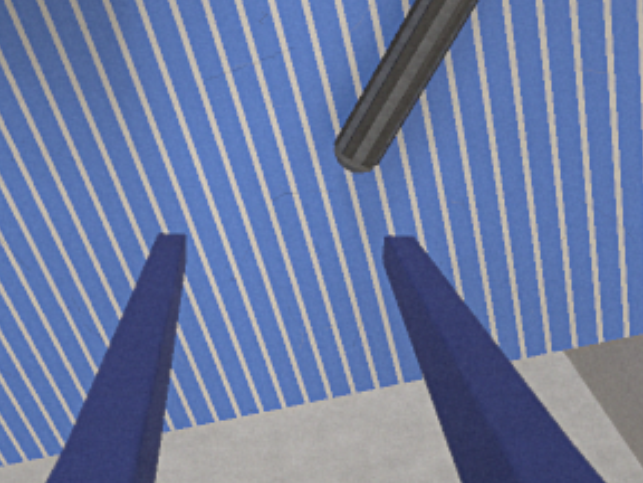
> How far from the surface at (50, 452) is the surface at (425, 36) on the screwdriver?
24.7 cm
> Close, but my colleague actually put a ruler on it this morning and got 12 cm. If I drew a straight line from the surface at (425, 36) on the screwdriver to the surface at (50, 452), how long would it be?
12 cm
